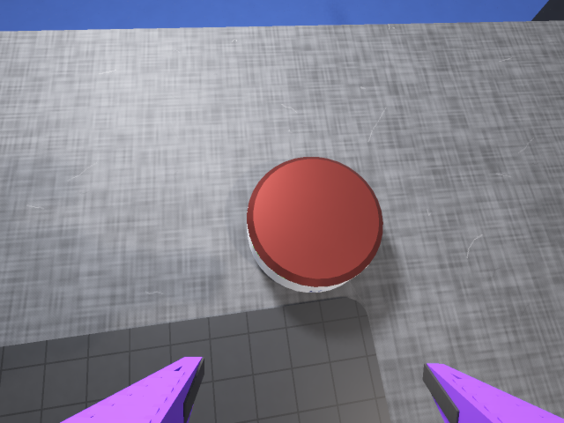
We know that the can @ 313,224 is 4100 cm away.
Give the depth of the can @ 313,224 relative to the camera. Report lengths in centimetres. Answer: That 4100 cm doesn't fit this picture. I'd estimate 21.1 cm.
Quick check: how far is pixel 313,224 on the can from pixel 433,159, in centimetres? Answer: 12.6 cm
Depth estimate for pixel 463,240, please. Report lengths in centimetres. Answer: 25.3 cm
